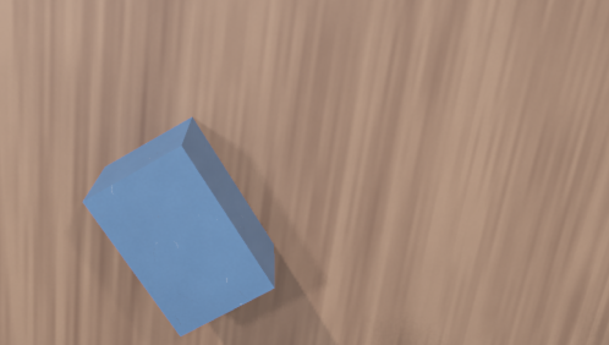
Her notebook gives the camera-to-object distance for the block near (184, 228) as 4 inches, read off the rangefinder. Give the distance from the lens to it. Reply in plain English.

It's 4 inches away.

